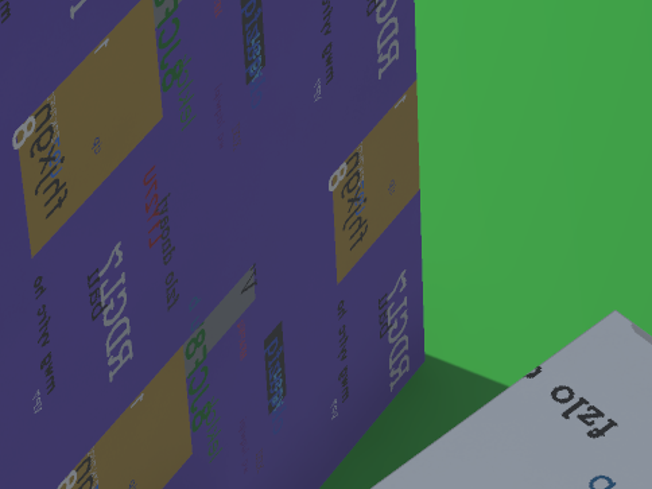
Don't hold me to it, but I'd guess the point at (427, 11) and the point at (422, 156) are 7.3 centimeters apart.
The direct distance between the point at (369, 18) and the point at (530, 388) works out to 9.8 centimeters.
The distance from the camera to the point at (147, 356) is 99.3 centimeters.
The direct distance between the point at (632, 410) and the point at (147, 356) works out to 12.4 centimeters.
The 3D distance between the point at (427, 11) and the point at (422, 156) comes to 5.7 centimeters.
